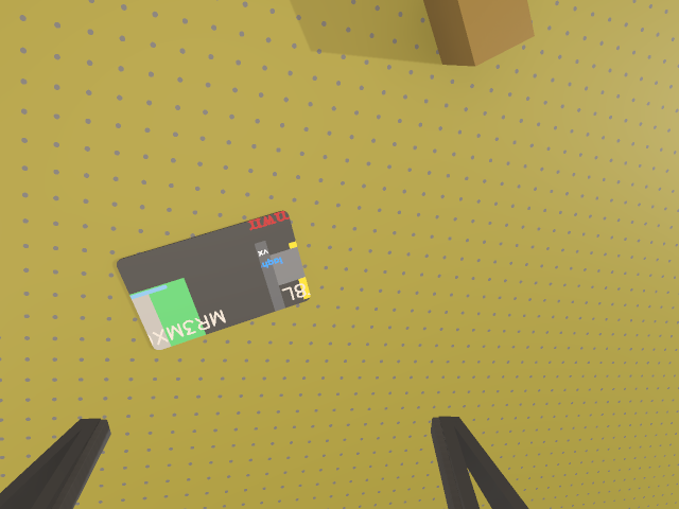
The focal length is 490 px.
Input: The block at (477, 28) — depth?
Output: 21.3 cm
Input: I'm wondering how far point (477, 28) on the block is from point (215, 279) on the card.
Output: 17 cm
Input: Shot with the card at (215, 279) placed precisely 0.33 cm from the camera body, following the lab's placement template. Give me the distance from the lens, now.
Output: That 0.33 cm doesn't fit this picture. I'd estimate 25.3 cm.
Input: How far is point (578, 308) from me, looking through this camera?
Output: 33.6 cm
